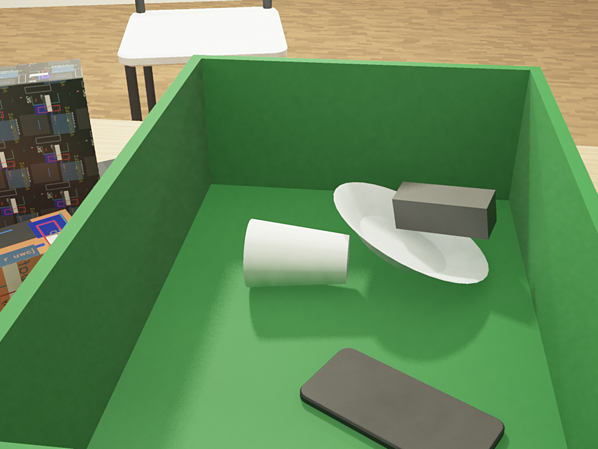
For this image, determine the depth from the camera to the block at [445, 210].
756 mm.

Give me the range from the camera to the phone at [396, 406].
600 mm.

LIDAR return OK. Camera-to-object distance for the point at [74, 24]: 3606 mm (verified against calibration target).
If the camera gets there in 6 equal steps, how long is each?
601 mm.

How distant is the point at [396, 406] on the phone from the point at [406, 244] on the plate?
216 mm.

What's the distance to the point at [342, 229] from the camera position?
836 mm.

